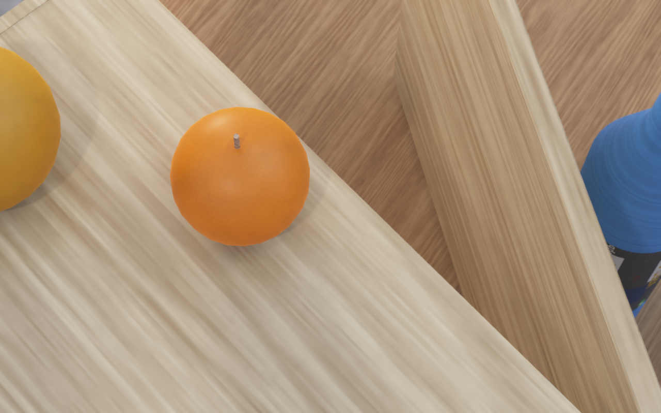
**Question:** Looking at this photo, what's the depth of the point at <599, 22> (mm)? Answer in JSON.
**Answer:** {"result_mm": 1047}

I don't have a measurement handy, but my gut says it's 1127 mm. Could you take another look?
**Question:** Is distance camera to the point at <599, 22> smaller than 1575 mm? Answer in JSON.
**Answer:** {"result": true}

